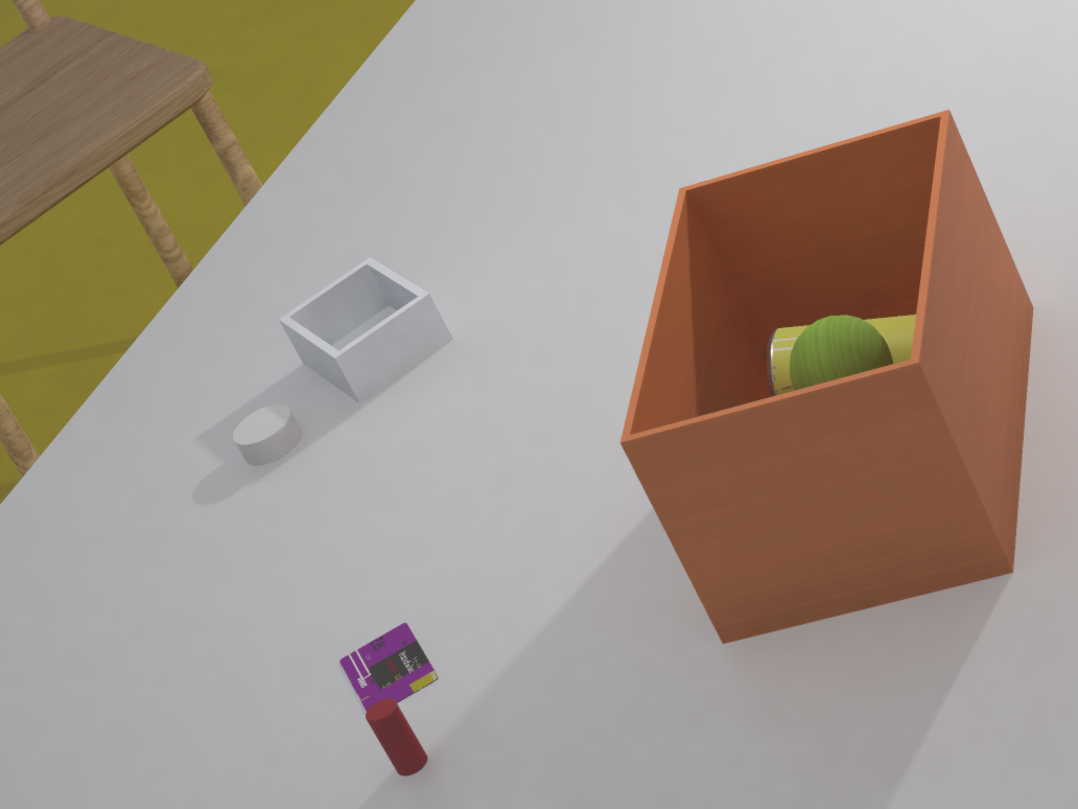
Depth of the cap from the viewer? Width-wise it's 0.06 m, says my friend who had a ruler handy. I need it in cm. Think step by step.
Physical size ≈ 6.0 cm (your figure)
Opposite edges: (240, 450), (295, 419)
Apparent size = √((295 − 240)² + (450 − 419)²) = 63 px
Focal length ≈ 3520 px
Depth = focal length × physical size / apparent size = 3520 × 6.0 / 63 = 335.2 cm
